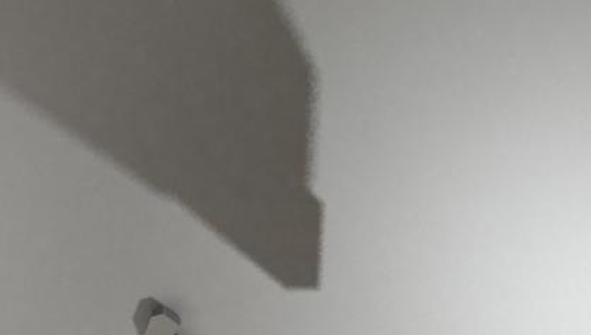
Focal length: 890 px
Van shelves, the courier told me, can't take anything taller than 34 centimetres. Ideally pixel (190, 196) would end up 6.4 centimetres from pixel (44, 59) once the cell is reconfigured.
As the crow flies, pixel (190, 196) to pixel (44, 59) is 3.2 centimetres.
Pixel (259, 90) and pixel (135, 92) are 2 centimetres apart.
